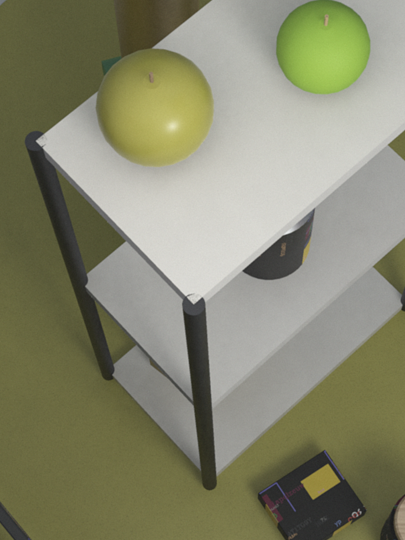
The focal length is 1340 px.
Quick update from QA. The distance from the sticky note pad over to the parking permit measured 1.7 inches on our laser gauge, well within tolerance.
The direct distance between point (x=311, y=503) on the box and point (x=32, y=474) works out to 12 inches.
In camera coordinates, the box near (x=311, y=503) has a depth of 54 inches.
